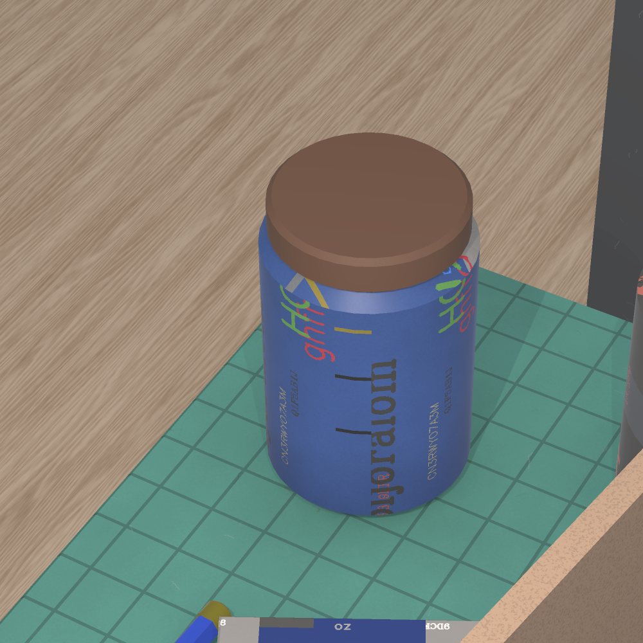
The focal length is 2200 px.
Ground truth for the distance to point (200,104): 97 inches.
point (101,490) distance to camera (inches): 80.3
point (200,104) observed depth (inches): 97
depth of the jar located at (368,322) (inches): 29.3
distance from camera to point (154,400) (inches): 83.6
